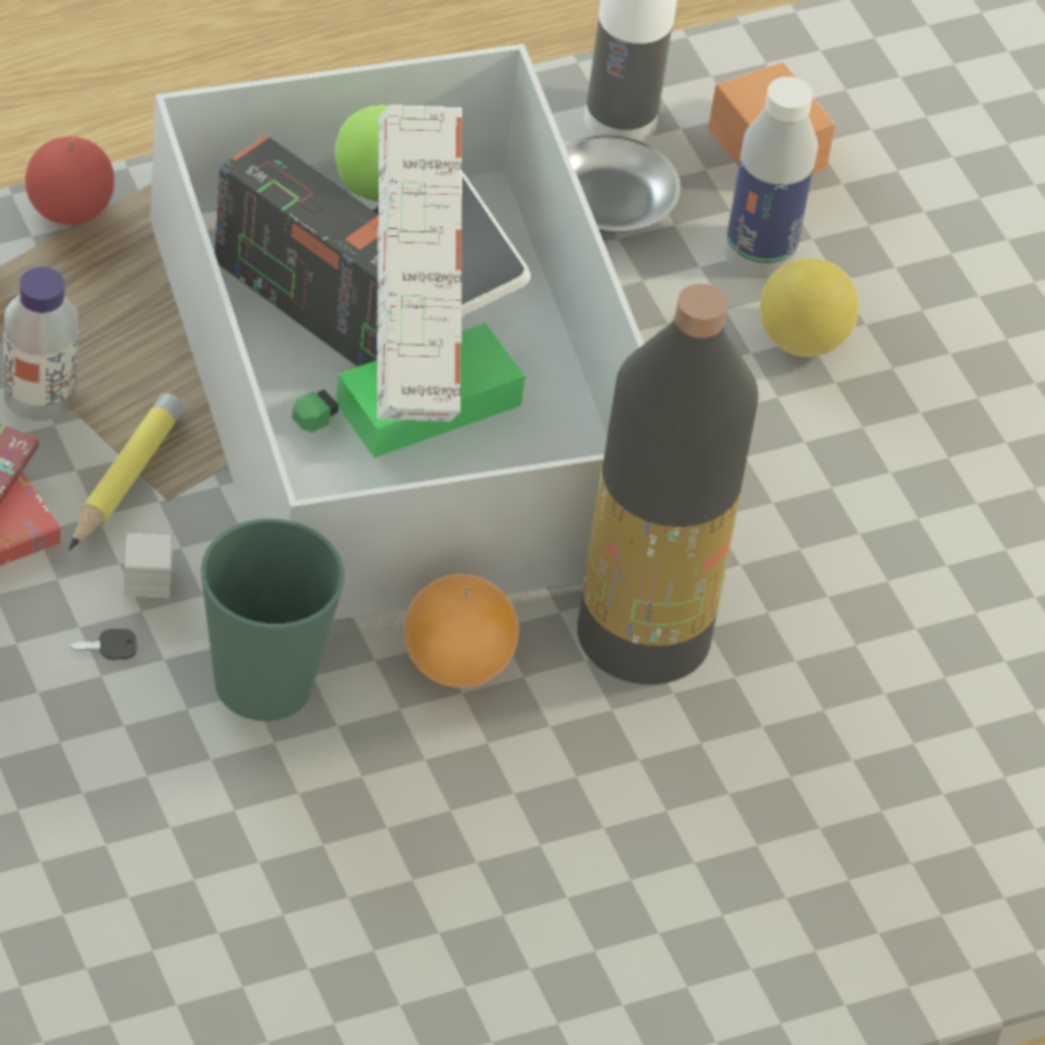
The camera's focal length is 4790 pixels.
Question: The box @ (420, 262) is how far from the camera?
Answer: 310 cm

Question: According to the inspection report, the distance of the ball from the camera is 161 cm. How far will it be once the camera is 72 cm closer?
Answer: 89 cm

